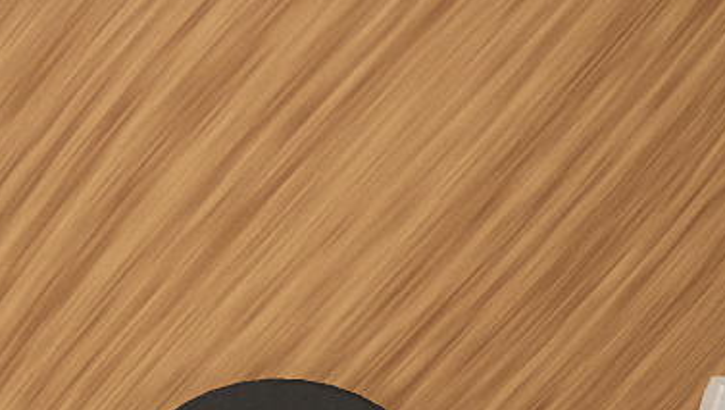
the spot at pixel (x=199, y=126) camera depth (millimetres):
173
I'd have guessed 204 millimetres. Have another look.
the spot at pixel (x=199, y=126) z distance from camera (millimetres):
173
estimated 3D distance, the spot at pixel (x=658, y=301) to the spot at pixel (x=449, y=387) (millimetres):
70
